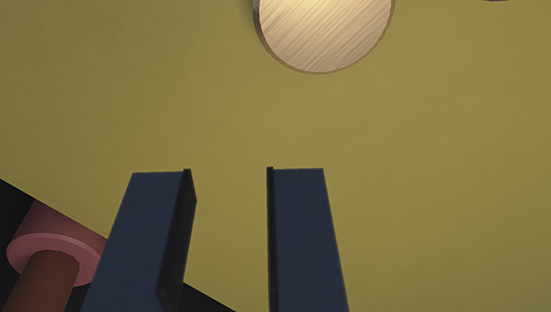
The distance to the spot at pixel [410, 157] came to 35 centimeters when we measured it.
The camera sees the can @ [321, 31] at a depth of 23.2 centimeters.
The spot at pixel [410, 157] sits 35 centimeters from the camera.
